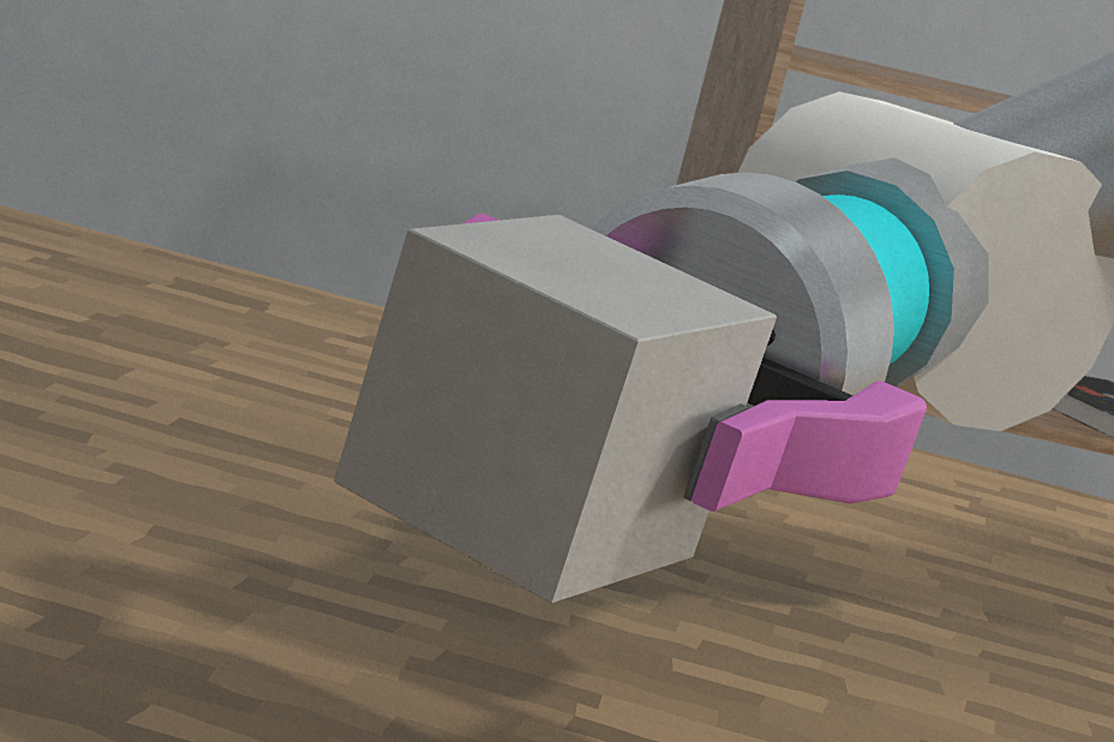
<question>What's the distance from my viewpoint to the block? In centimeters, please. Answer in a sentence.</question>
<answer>The block sits about 50.4 cm away.</answer>
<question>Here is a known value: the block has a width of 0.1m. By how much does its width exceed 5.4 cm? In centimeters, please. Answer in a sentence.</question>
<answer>Going by the figure you gave, it's 4.6 cm.</answer>
